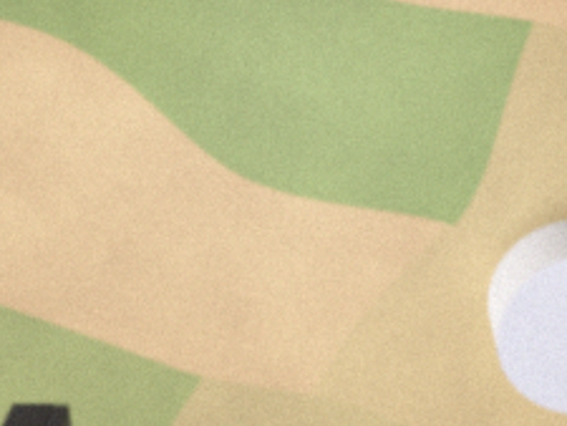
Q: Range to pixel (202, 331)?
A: 27.6 centimeters
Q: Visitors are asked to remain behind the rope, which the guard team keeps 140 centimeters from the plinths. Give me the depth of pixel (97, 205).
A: 26.3 centimeters
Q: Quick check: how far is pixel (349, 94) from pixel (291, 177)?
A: 2.3 centimeters
